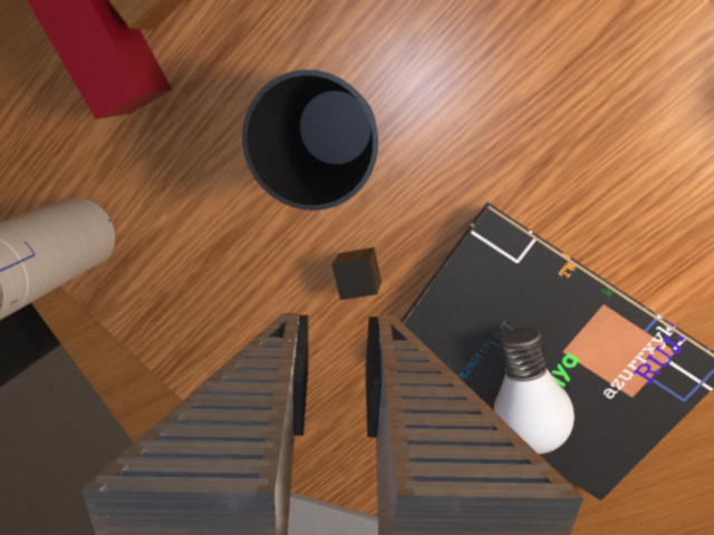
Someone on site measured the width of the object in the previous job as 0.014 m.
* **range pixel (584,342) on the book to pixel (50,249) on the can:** 0.351 m.
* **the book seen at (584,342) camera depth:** 0.426 m.
